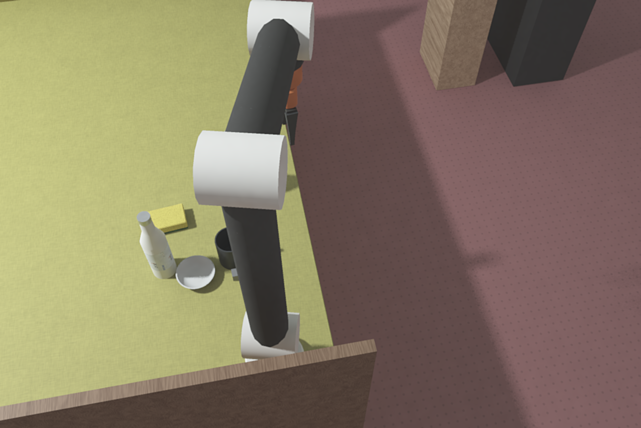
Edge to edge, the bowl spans 0.1 m.
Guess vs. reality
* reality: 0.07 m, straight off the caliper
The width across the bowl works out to 0.07 m.
